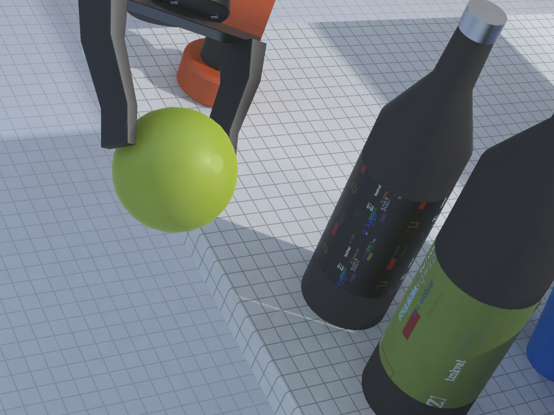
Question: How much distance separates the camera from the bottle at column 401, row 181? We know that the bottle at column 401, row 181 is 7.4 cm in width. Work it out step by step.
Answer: Real size = 7.4 cm (from the question)
Opposite edges: (366, 141), (455, 185)
Size in the image = √((455 - 366)² + (185 - 141)²) = 99 px
Focal length ≈ 1290 px
Depth = focal length × real size / size in the image = 1290 × 7.4 / 99 = 96.4 cm
